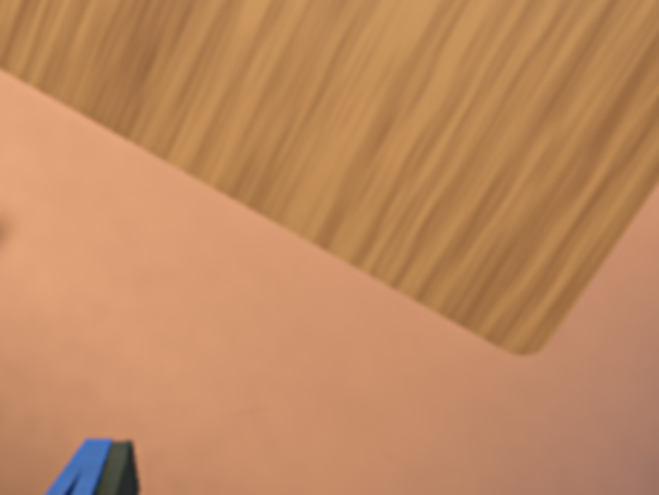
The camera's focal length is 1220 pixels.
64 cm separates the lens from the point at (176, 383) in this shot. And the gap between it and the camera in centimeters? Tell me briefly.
64 cm.
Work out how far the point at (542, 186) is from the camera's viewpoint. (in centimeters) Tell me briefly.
53.3 cm.
